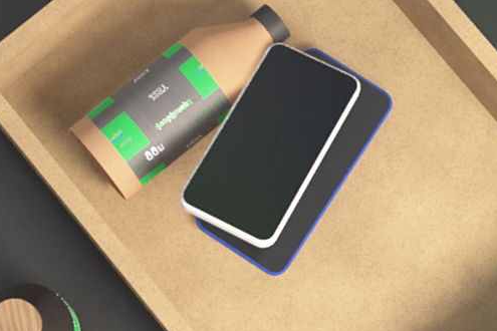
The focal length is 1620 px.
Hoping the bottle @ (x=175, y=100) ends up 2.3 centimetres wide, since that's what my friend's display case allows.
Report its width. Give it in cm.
I'd estimate 6.4 centimeters.
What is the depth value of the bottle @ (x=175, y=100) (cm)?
Roughly 113.9 centimeters.
